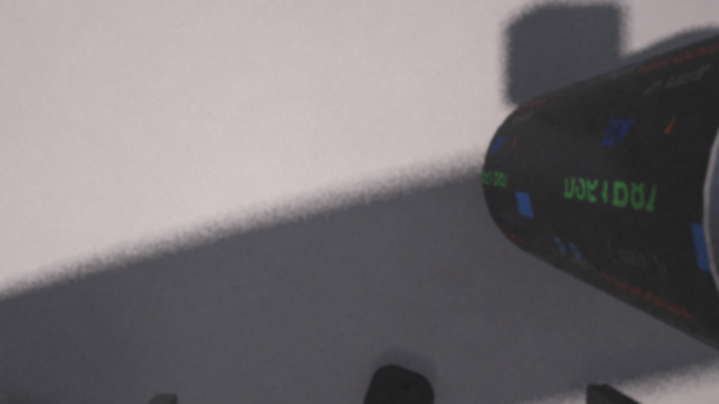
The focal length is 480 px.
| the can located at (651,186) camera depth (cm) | 8 |
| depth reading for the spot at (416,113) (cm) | 19 |
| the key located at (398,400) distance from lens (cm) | 19 |
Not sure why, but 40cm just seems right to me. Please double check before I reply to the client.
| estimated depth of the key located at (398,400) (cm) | 19 |
